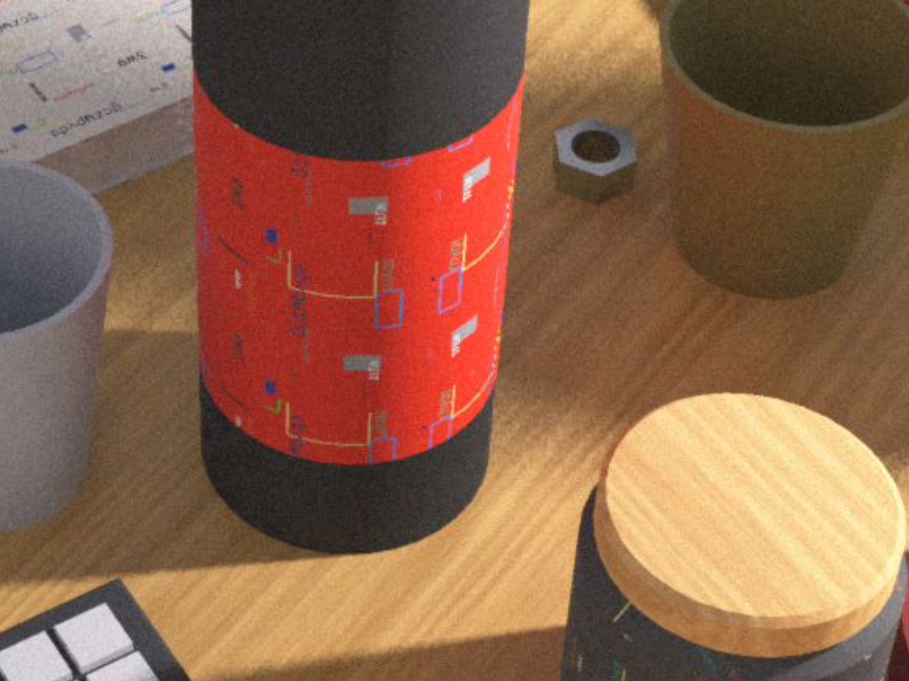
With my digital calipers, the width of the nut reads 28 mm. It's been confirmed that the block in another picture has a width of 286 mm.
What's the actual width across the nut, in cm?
2.8 cm.

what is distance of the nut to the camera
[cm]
86.8 cm.

